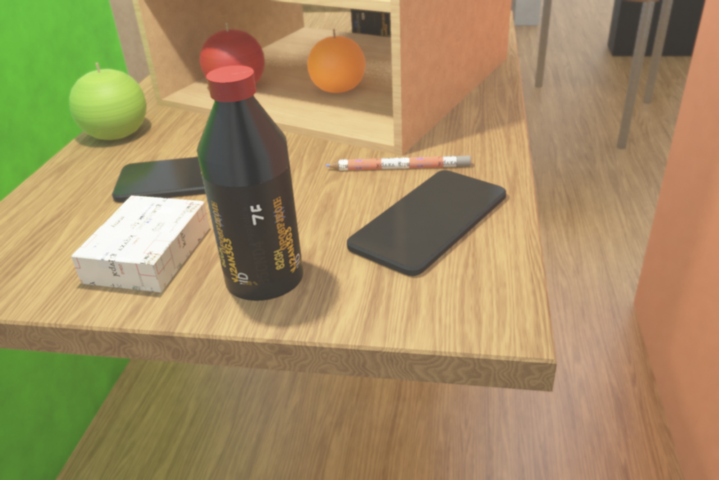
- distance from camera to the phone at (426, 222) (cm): 54
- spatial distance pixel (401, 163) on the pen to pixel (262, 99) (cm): 24
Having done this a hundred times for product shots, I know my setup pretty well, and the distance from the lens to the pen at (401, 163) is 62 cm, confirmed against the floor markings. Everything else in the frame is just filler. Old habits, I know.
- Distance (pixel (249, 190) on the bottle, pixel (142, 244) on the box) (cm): 12
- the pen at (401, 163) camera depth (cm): 62
